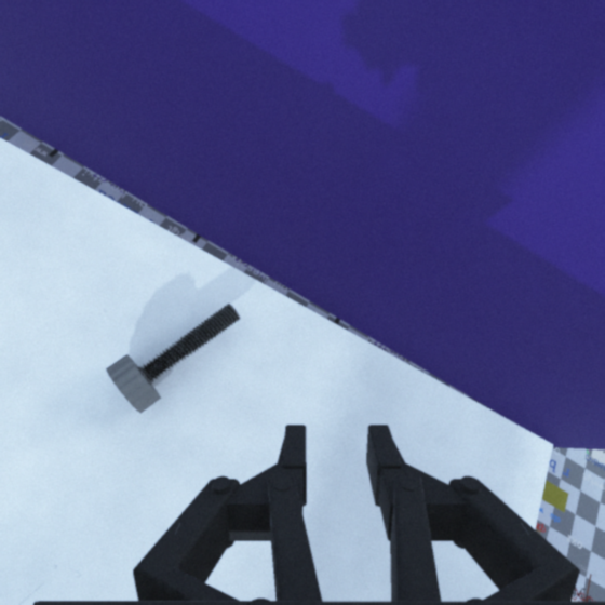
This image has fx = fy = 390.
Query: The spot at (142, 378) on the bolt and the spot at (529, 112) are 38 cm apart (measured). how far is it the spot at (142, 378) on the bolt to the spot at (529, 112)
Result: 38 cm
